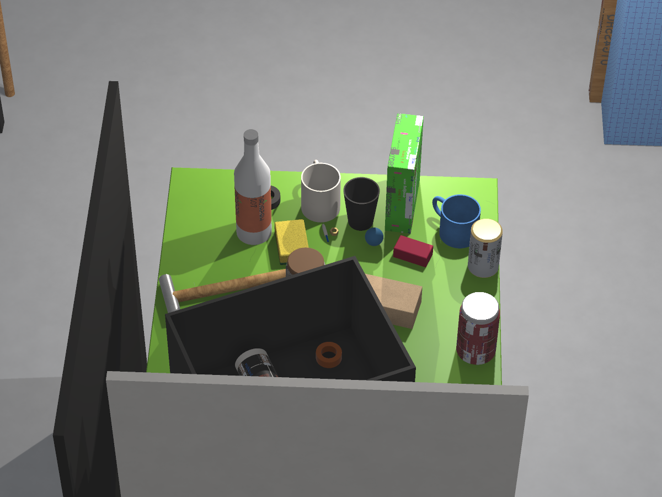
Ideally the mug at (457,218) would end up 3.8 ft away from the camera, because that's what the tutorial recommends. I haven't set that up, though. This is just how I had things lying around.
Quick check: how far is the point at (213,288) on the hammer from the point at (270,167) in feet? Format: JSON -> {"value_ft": 4.5}
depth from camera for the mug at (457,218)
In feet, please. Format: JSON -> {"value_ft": 14.2}
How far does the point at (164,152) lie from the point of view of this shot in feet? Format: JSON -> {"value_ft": 18.1}
